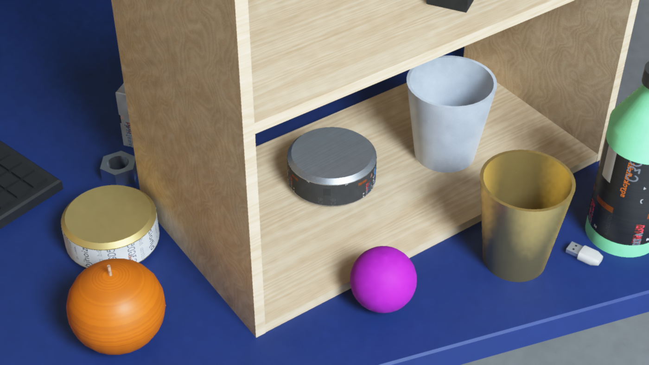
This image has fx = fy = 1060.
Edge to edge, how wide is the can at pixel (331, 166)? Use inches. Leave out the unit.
3.3

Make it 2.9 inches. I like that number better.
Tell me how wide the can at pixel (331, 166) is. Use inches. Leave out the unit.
3.3

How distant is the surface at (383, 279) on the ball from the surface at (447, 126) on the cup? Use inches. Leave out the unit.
7.3

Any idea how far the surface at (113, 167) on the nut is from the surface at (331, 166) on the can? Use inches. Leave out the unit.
8.8

